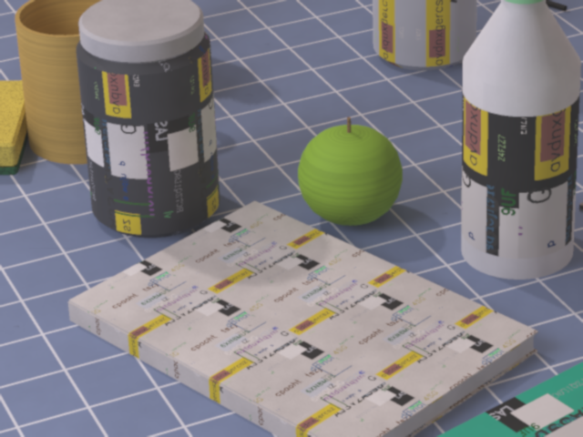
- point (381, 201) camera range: 1253 mm
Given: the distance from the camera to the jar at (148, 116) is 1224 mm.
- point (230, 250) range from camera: 1230 mm
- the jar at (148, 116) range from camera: 1224 mm
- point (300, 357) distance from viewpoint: 1127 mm
